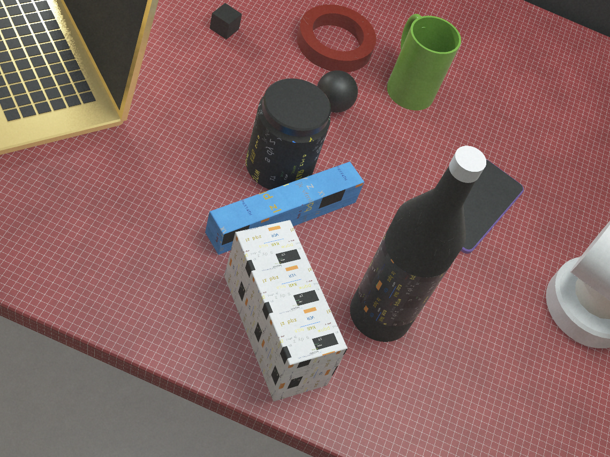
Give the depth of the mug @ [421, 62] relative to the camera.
117 cm
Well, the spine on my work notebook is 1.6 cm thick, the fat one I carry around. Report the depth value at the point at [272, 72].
122.8 cm
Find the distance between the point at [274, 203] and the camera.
104.6 cm
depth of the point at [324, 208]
109.5 cm
